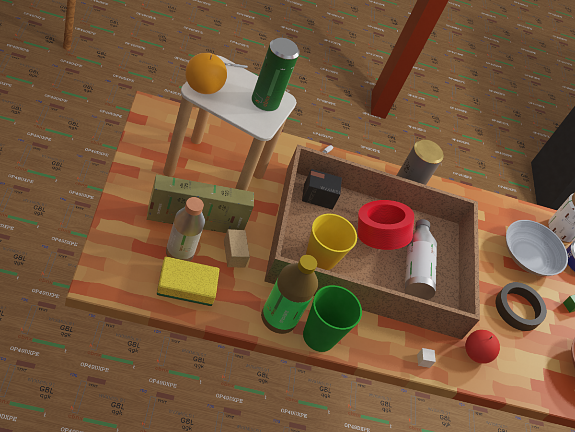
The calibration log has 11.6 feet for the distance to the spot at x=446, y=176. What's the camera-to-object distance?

11.6 feet

